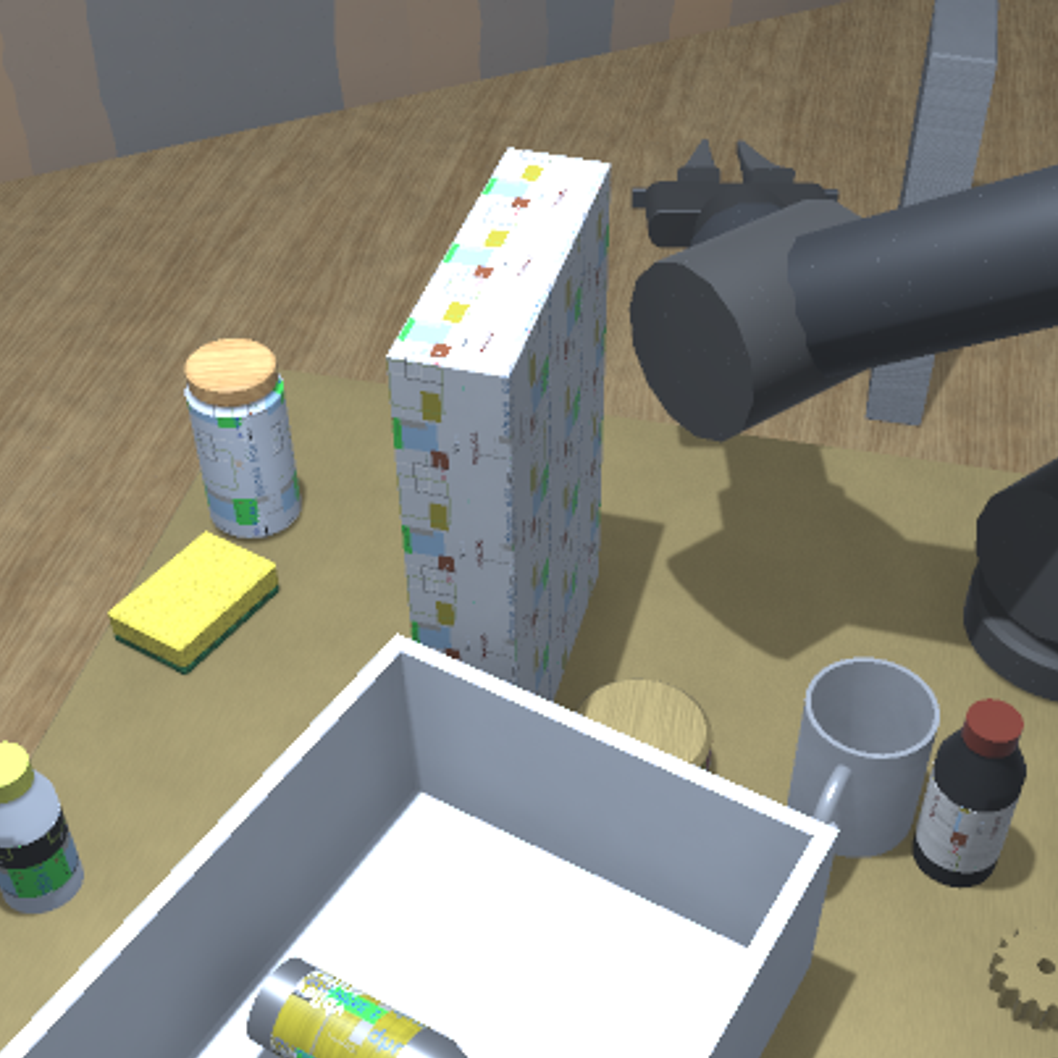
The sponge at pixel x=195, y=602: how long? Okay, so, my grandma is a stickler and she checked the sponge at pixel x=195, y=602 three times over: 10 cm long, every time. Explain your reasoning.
True size = 10.0 cm (as stated)
There's nothing to calculate: the length is 10.0 cm.
